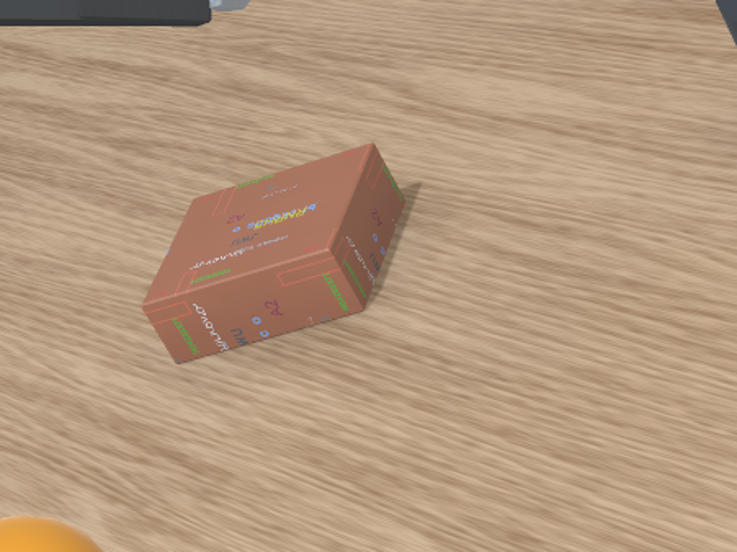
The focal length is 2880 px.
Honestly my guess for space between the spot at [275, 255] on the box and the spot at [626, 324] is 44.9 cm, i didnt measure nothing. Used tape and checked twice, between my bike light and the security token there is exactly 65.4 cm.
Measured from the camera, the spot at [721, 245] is 97.1 cm away.
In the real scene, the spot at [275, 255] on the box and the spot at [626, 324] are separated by 15.6 cm, point to point.
